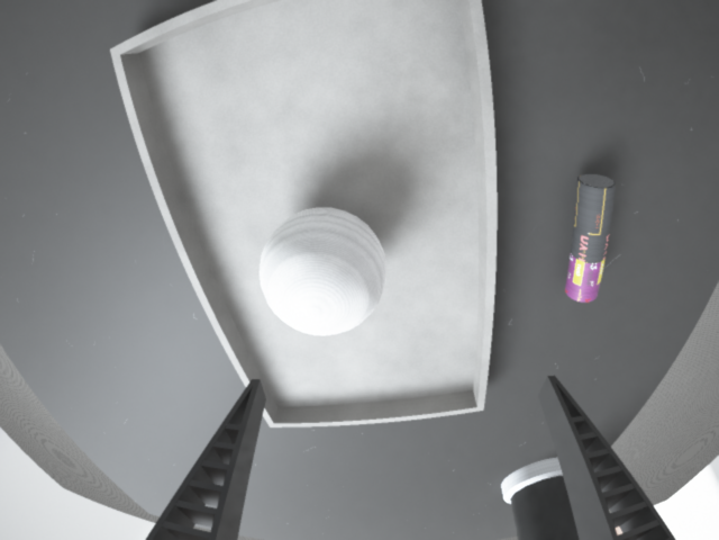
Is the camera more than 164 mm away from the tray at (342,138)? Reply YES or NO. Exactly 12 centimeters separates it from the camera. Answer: NO
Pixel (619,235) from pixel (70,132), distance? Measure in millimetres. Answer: 253 mm
